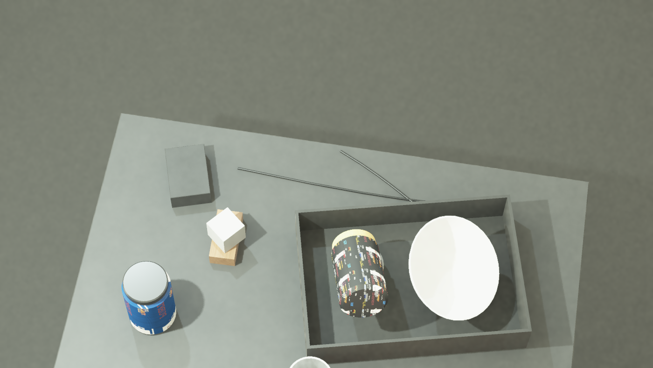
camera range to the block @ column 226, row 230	2.6 meters
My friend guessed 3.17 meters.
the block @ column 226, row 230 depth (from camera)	2.6 meters
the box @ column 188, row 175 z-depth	2.69 meters
